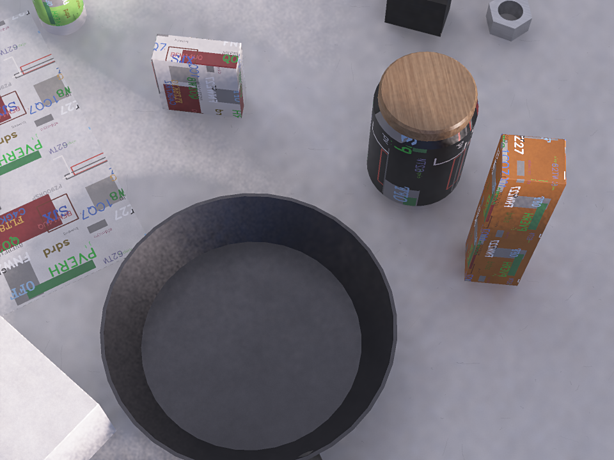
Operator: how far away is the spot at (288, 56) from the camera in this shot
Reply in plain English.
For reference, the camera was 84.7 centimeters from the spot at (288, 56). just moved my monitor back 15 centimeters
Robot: 84.7 centimeters, as you mentioned.
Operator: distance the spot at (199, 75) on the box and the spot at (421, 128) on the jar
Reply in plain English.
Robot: Straight line: 18.8 centimeters.
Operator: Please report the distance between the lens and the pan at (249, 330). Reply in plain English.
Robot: That's 73.5 centimeters.
